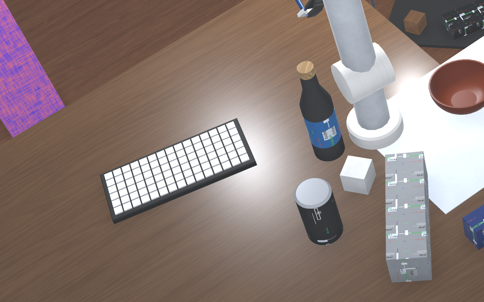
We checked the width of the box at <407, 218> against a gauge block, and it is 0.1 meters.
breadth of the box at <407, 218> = 0.1 meters
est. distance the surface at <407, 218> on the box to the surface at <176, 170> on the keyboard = 0.68 meters
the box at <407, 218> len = 0.32 meters
